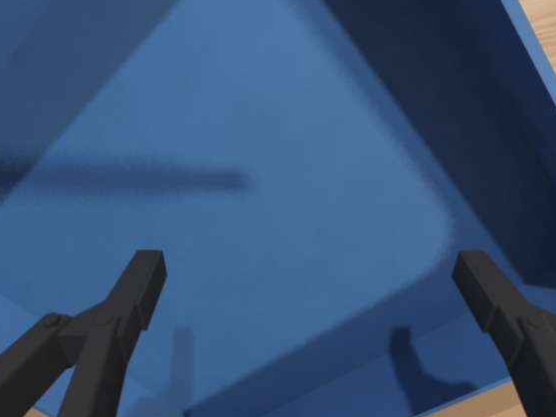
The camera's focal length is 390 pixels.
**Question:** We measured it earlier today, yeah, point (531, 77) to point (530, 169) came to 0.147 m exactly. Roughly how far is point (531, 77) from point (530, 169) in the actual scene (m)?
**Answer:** 0.147

